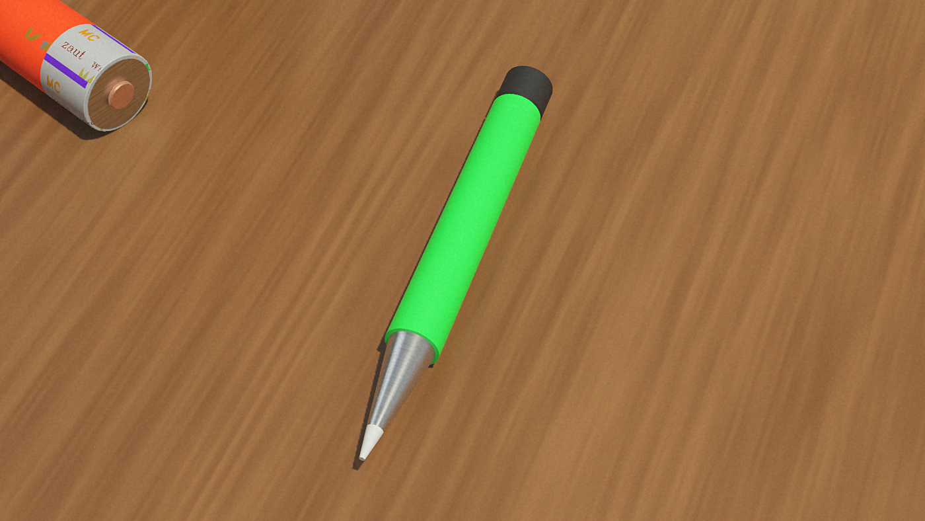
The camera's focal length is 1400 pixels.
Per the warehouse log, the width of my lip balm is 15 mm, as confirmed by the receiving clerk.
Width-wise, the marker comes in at 12 mm.
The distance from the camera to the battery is 333 mm.
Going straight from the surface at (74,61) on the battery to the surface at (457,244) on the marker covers 104 mm.
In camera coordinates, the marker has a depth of 309 mm.
